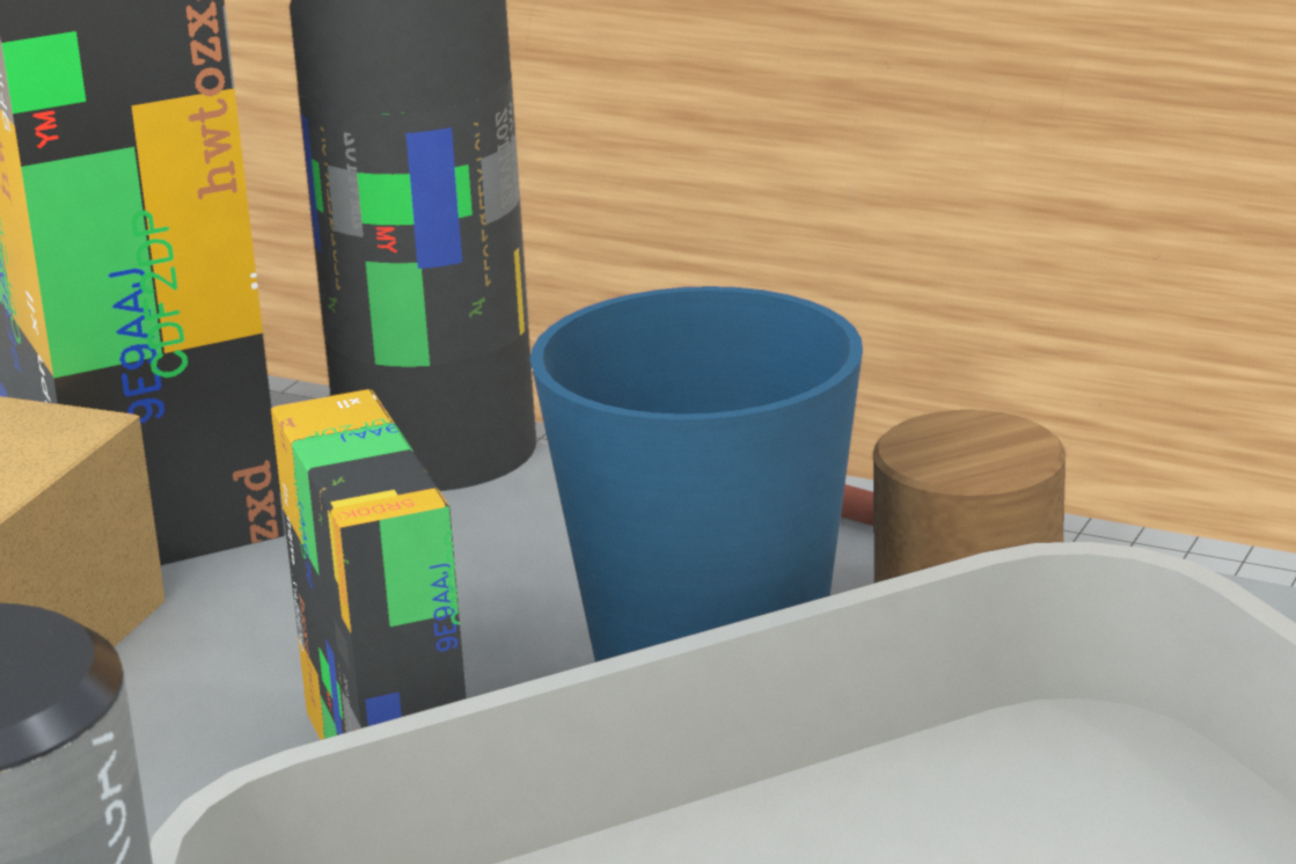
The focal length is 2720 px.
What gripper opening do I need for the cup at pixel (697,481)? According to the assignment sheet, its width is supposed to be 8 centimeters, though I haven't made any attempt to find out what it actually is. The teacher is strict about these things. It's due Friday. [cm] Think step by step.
Distance from the camera ≈ 64.5 cm
Edge pixels: (559, 489), (852, 426)
Size in the image = √((852 − 559)² + (489 − 426)²) = 300 px
Real size = distance from the camera × size in the image ÷ focal length = 64.5 × 300 ÷ 2720 = 7.1 cm
